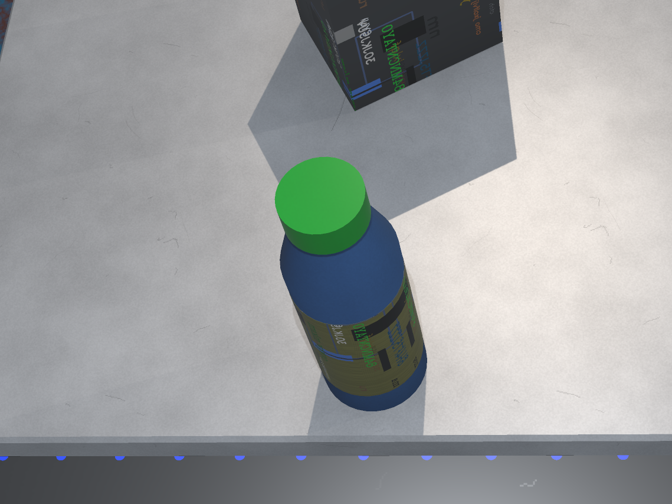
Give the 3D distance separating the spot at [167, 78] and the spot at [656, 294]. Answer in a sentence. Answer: The vector from the spot at [167, 78] to the spot at [656, 294] has a length of 25.2 centimeters.
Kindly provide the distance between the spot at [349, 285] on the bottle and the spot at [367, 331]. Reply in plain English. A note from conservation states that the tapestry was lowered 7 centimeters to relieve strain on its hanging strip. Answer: Straight-line distance, the spot at [349, 285] on the bottle to the spot at [367, 331]: 3 centimeters.
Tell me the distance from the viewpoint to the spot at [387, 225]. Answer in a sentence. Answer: The camera is separated from the spot at [387, 225] by 46.5 centimeters.
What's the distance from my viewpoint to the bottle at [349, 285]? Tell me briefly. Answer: The bottle at [349, 285] sits 45.4 centimeters from the camera.
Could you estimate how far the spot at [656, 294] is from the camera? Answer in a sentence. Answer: The distance between the lens and the spot at [656, 294] is 54 centimeters.
